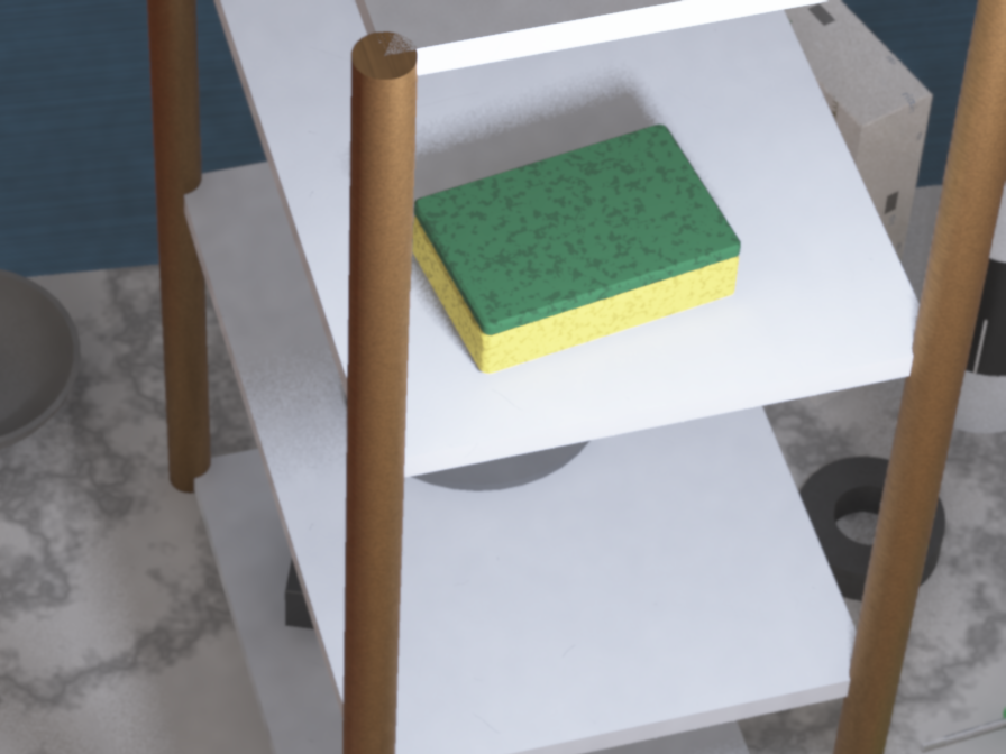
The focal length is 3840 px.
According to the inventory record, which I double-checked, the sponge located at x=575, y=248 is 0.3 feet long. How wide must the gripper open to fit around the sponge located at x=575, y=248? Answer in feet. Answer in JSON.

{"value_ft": 0.2}

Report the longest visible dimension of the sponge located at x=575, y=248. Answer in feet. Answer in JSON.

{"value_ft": 0.3}

